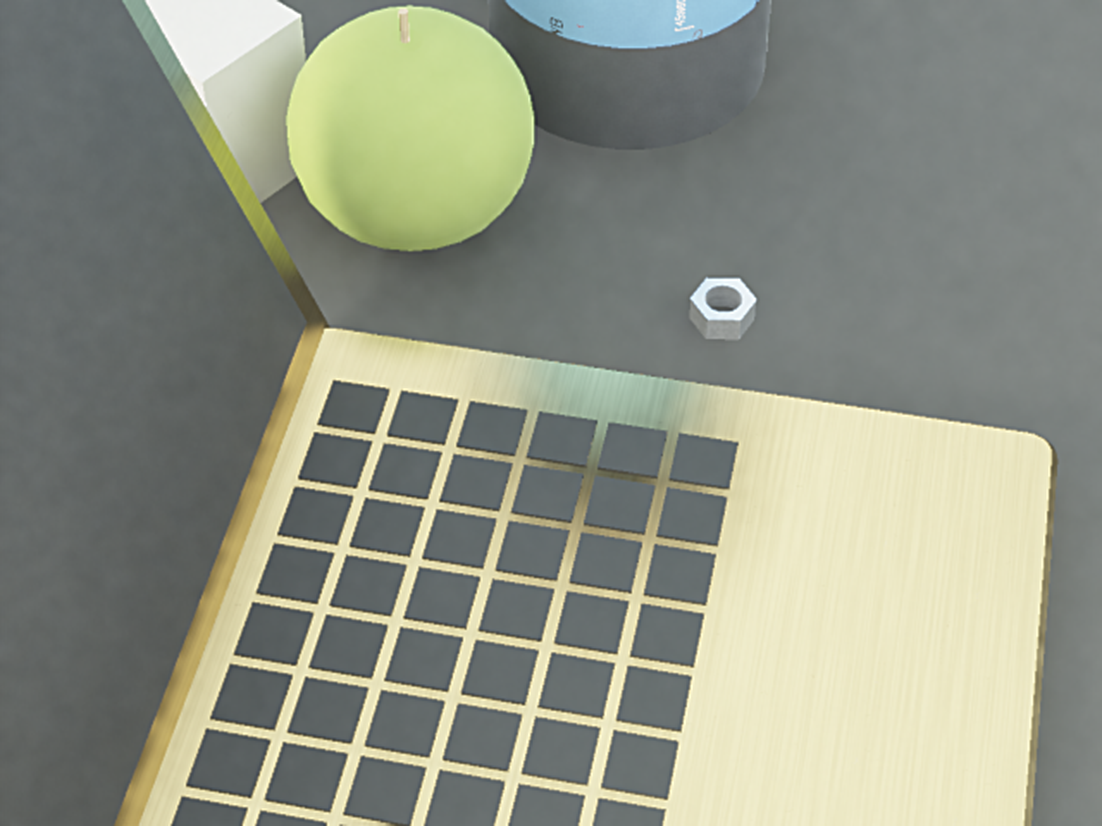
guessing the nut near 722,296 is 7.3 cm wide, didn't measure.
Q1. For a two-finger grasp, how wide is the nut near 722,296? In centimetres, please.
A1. It's about 1.8 cm across.

